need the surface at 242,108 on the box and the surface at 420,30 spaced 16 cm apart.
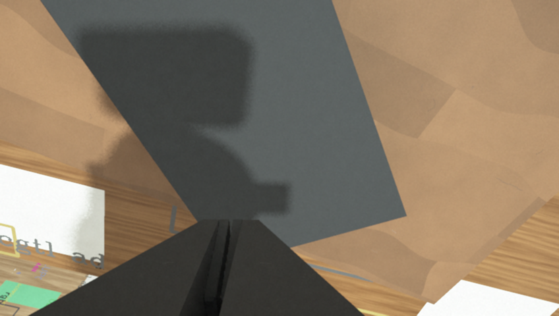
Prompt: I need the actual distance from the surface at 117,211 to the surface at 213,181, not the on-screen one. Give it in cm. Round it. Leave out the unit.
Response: 11

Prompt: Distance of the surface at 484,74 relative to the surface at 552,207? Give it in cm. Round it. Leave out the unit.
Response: 10

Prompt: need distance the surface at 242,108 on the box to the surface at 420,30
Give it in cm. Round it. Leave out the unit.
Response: 9

